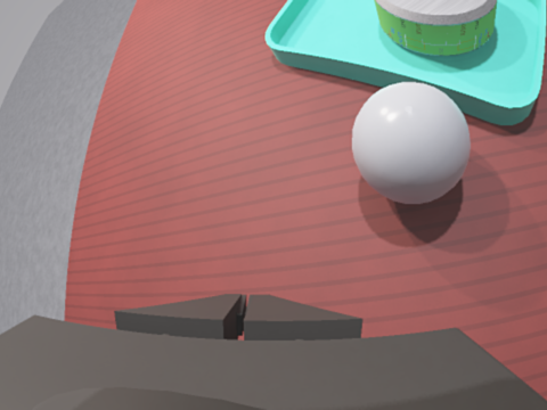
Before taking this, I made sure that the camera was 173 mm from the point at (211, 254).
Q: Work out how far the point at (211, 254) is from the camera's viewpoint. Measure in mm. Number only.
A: 173
